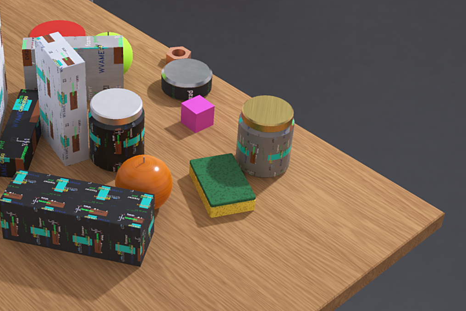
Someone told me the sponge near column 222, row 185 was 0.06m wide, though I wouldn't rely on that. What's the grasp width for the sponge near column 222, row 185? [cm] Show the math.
Depth ~ 129.2 cm
Endpoints: (200, 195), (243, 174)
Span in pixels = sqrt((243 - 200)**2 + (195 - 174)**2) = 48 px
Focal length ~ 900 px
Real span = depth * span in pixels / focal length = 129.2 * 48 / 900 = 6.9 cm
